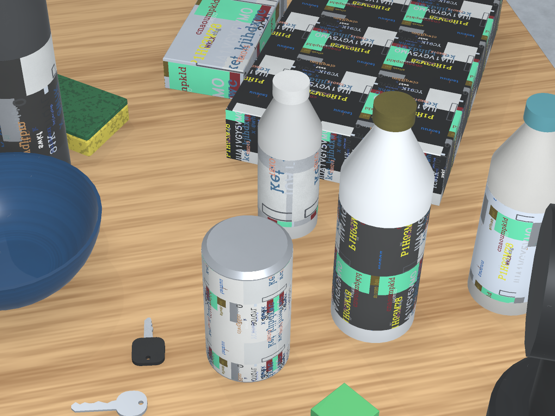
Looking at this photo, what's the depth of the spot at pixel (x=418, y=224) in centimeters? 78.5
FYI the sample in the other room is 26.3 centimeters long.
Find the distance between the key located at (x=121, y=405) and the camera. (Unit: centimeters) 81
